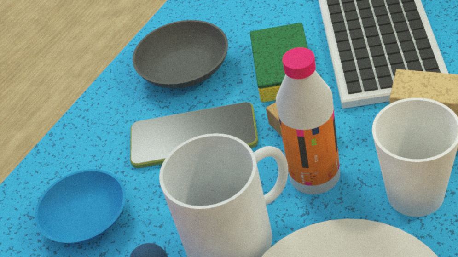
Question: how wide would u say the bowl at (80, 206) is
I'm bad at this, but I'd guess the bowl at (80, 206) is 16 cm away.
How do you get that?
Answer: Depth ≈ 81.2 cm
Edges: (38, 227), (123, 185)
Span in the image = sqrt((123 - 38)^2 + (227 - 185)^2) = 95 px
Focal length ≈ 760 px
Physical span = depth * span in the image / focal length = 81.2 * 95 / 760 = 10.2 cm
